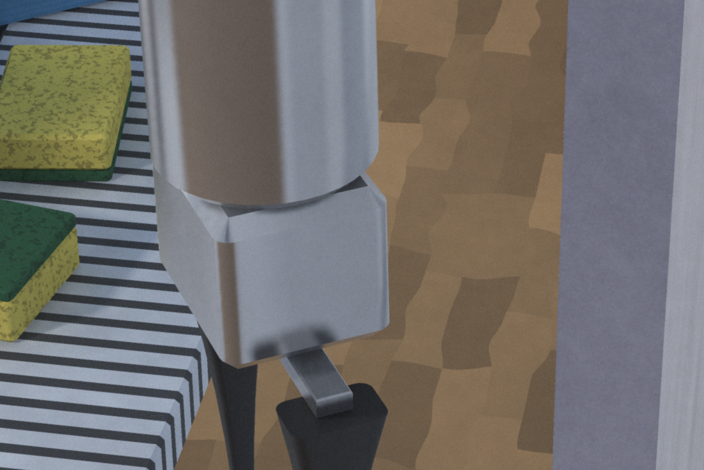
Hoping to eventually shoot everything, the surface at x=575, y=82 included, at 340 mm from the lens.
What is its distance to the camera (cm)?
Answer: 45.4
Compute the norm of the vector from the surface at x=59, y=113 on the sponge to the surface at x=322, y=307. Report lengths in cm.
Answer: 59.2
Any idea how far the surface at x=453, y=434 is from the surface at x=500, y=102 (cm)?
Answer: 62.1
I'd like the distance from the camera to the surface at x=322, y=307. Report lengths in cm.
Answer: 66.2
